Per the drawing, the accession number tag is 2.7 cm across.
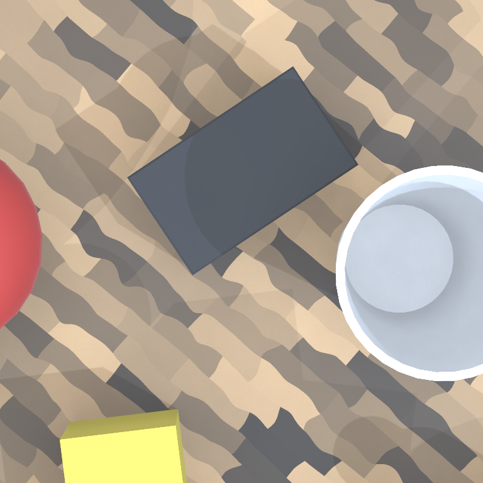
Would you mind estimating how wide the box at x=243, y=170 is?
About 4.5 cm.
